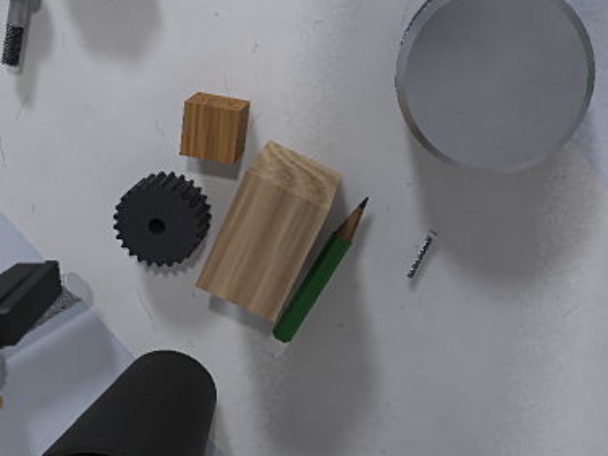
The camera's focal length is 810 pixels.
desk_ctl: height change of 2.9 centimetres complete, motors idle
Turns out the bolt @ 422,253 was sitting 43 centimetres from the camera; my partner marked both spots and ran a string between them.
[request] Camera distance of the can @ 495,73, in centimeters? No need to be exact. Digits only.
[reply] 36
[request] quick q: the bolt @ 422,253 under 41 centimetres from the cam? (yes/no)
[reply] No.
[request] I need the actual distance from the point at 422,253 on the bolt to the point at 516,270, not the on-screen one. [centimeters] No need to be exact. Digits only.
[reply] 5
